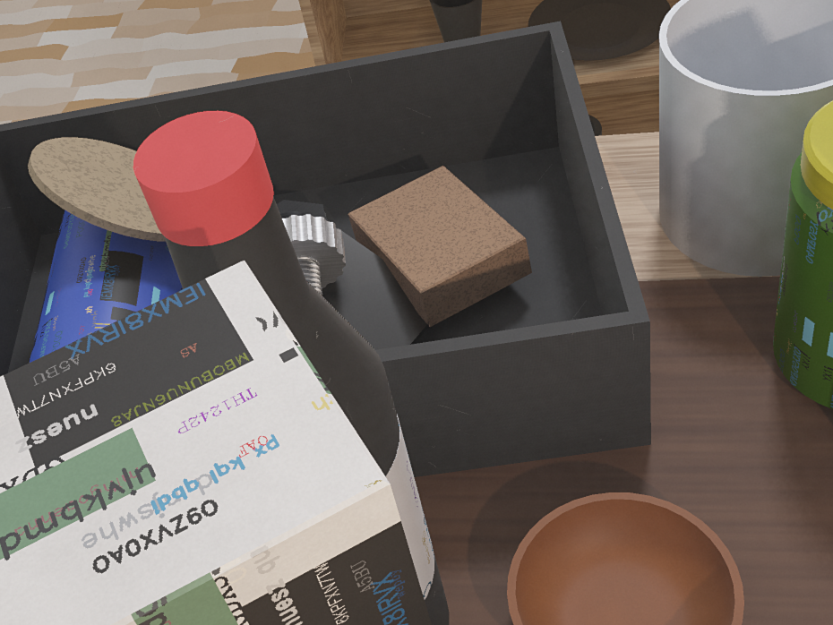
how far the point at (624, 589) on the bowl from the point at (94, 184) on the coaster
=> 28.2 centimeters
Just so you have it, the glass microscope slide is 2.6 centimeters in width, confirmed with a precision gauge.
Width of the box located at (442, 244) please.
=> 5.6 centimeters
